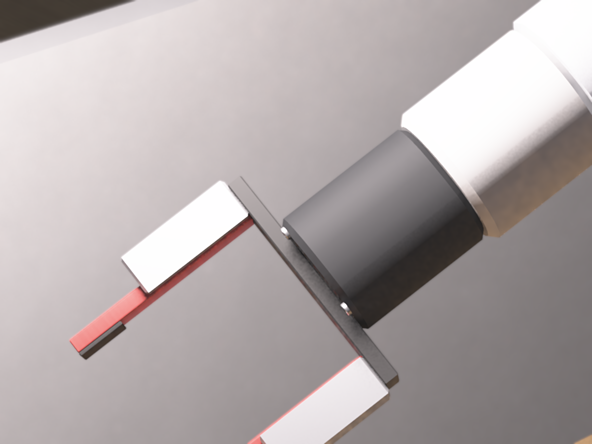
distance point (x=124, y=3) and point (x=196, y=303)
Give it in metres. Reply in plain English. The direct distance between point (x=124, y=3) and point (x=196, y=303) works out to 2.61 m.
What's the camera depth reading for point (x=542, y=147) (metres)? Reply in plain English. Along the camera's viewing axis, point (x=542, y=147) is 0.82 m out.
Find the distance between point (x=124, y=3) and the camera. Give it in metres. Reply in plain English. The distance from the camera to point (x=124, y=3) is 3.81 m.
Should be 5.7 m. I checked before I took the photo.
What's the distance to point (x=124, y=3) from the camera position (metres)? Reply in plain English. In camera coordinates, point (x=124, y=3) has a depth of 5.7 m.
